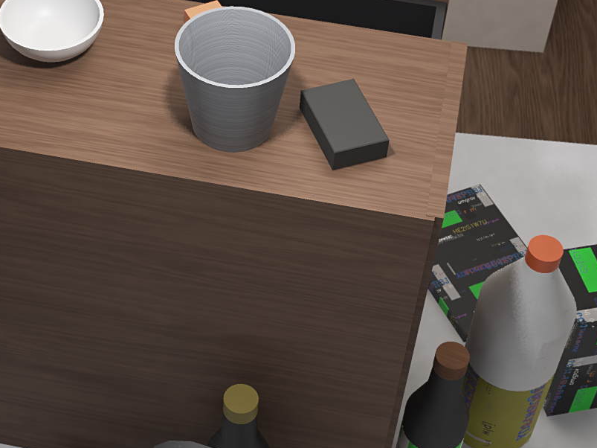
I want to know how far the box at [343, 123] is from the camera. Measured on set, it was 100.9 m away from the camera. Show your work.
100.9 m can't be right, so I'll go by the picture.
Real span ≈ 4.9 cm
Endpoints: (316, 138), (371, 108)
Span in pixels = √((371 - 316)² + (138 - 108)²) = 63 px
Focal length ≈ 1320 px
Distance from the camera = focal length × real span / span in pixels = 1320 × 4.9 / 63 = 102.7 cm
